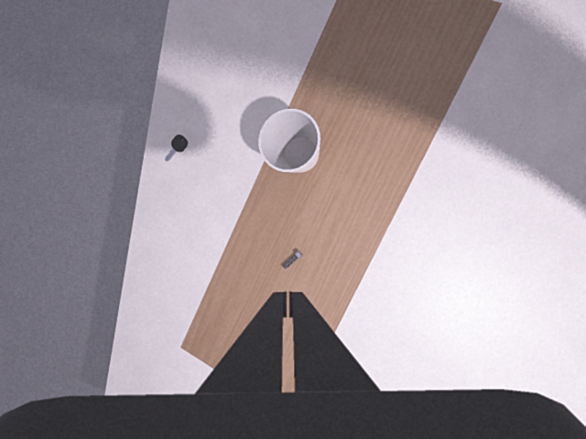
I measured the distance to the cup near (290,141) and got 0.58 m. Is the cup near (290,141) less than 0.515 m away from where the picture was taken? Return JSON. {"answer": false}
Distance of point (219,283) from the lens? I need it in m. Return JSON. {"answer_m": 0.62}
